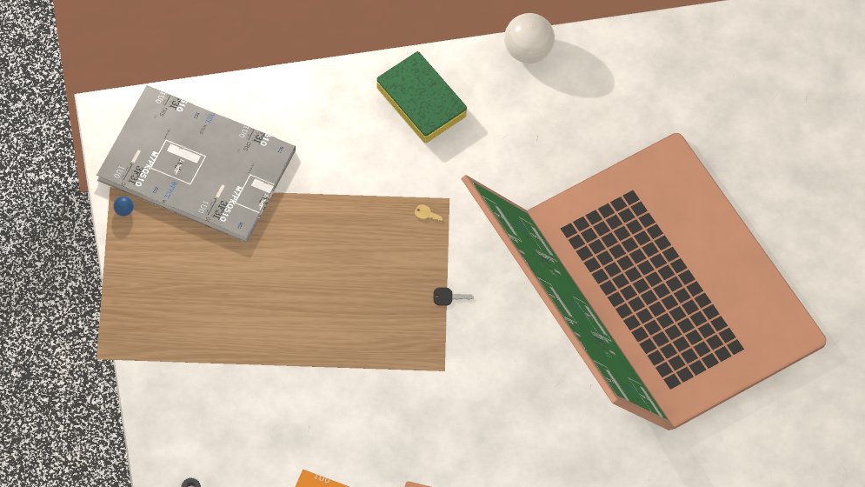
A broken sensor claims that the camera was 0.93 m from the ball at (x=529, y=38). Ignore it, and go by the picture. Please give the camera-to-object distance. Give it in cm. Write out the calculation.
Physical size: about 6.5 cm
Edge pixels: (504, 38), (554, 38)
Size in pixels = 554 - 504 = 50 px
Focal length: about 3620 px
Depth = focal length * physical size / size in pixels = 3620 * 6.5 / 50 = 470.6 cm
